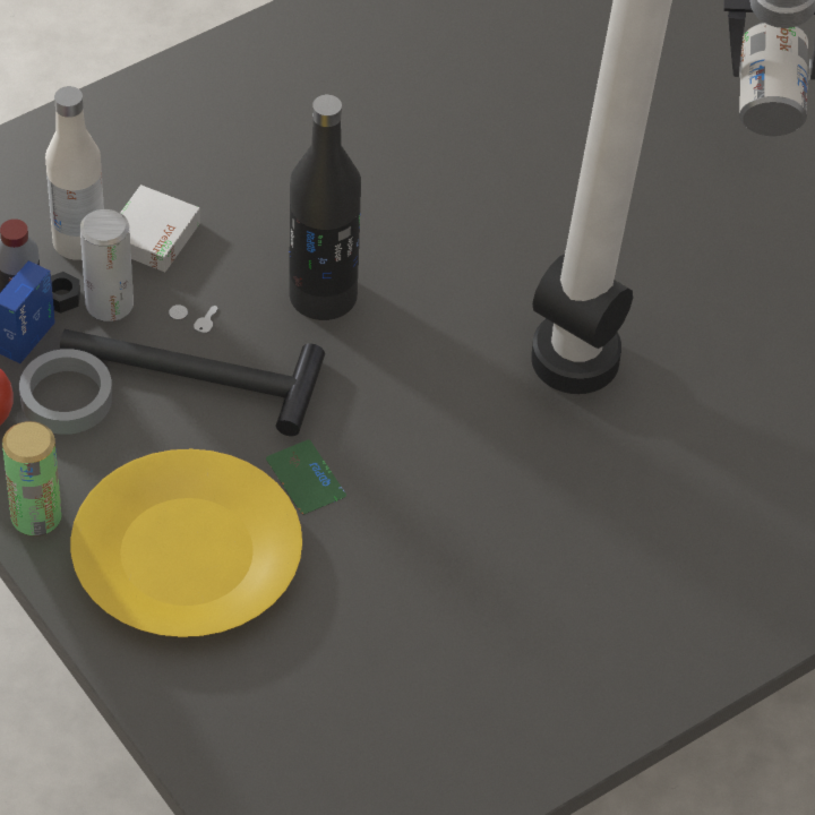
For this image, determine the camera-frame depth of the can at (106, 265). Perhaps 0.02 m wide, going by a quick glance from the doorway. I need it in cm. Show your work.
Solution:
Physical size ≈ 5.1 cm
Edge pixels: (83, 266), (130, 264)
Apparent size = √((130 - 83)² + (266 - 264)²) = 47 px
Focal length ≈ 3000 px
Depth = focal length · physical size / apparent size = 3000 · 5.1 / 47 = 325.5 cm
